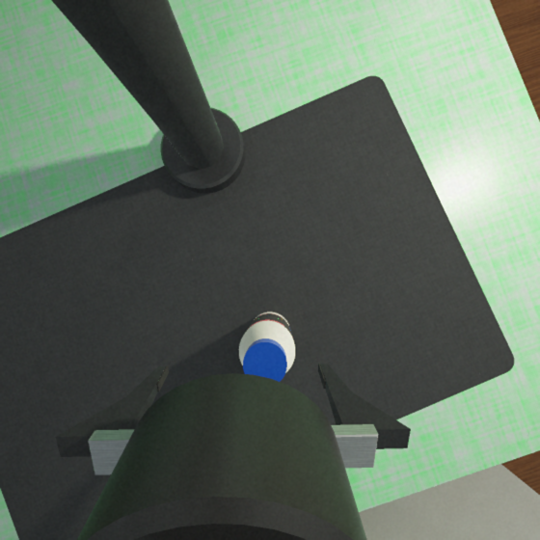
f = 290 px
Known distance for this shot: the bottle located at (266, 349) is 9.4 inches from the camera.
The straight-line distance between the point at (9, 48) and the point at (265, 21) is 14.7 inches.
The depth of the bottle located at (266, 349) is 9.4 inches.
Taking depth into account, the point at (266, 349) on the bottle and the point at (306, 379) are 6.9 inches apart.
